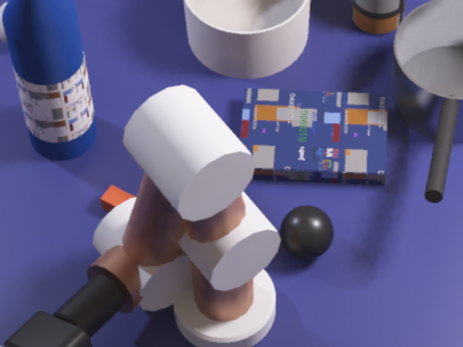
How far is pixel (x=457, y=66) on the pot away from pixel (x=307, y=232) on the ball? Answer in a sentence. My estimate is 0.37 metres.
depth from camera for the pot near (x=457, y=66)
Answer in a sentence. The pot near (x=457, y=66) sits about 1.99 metres away.
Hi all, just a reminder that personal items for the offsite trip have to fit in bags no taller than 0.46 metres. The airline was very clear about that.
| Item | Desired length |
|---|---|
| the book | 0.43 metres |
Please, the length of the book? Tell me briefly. 0.19 metres.
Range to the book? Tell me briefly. Roughly 1.91 metres.
